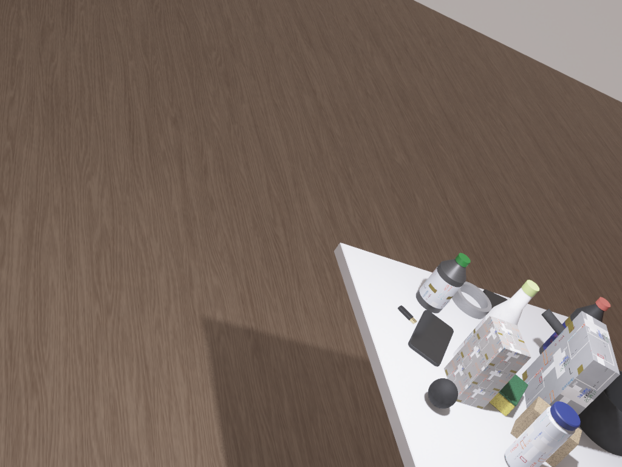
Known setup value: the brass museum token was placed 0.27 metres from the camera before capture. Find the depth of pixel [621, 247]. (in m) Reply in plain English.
I'd say 4.97 metres.
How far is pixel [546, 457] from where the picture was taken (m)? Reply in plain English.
1.73 metres from the camera.
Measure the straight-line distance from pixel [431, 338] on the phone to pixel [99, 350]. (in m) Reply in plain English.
It comes to 0.92 metres.
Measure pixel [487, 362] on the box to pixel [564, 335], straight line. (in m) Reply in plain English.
I get 0.26 metres.
